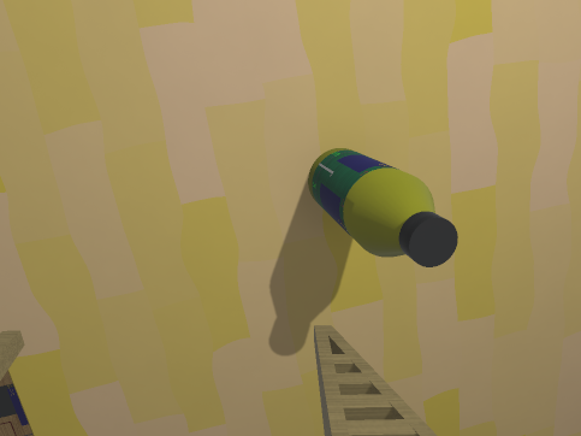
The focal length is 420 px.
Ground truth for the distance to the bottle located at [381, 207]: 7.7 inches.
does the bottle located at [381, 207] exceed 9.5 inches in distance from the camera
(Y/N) N
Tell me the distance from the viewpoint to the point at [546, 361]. 15.2 inches
